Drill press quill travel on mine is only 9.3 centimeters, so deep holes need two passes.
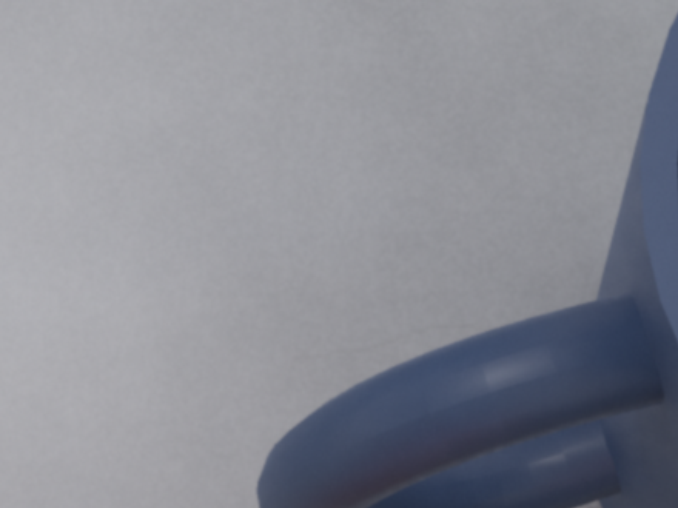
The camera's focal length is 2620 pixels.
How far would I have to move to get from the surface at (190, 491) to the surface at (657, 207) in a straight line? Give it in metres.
0.122 meters
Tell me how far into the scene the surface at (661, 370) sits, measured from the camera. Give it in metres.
0.22 meters
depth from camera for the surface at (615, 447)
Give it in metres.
0.276 meters
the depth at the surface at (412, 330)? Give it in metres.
0.32 meters
